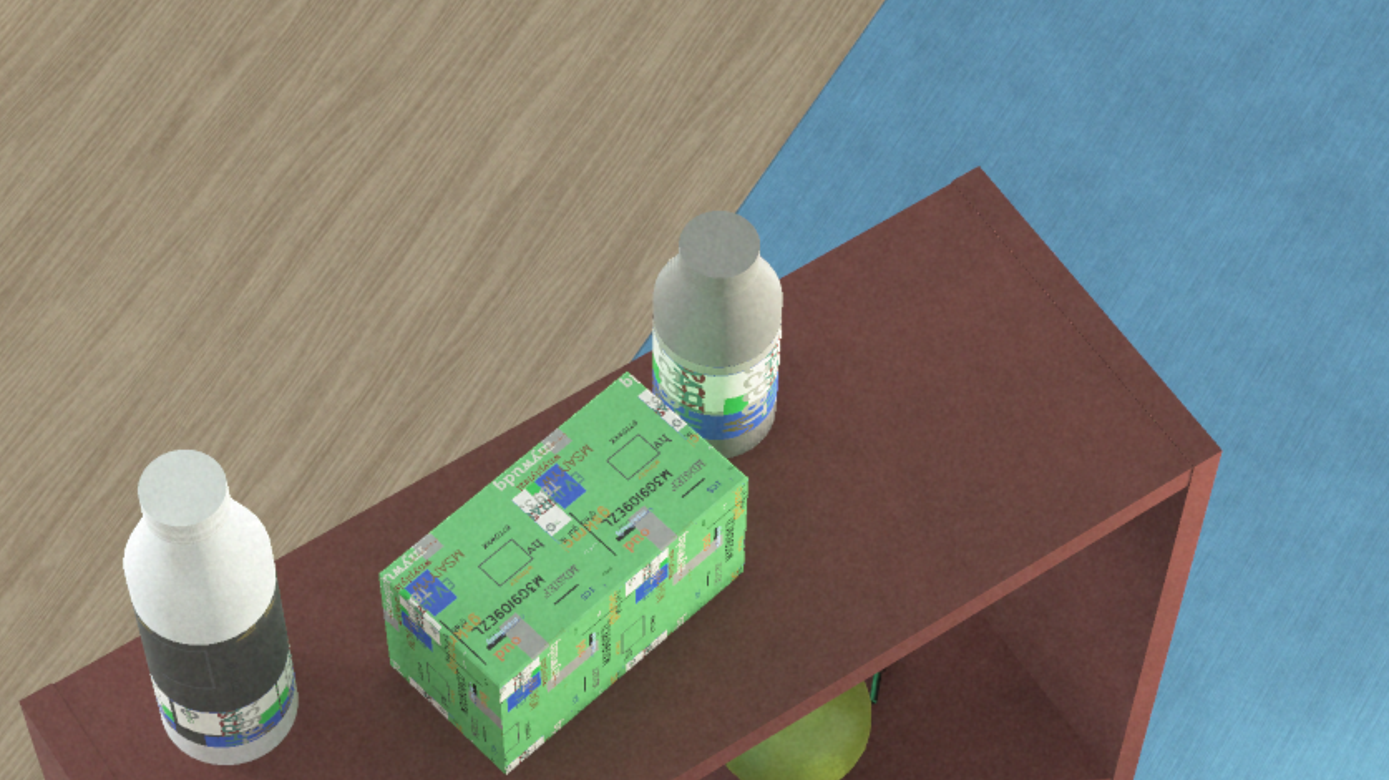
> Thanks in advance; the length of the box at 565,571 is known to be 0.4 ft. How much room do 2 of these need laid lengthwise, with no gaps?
0.8 ft
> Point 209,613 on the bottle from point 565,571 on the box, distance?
about 0.4 ft
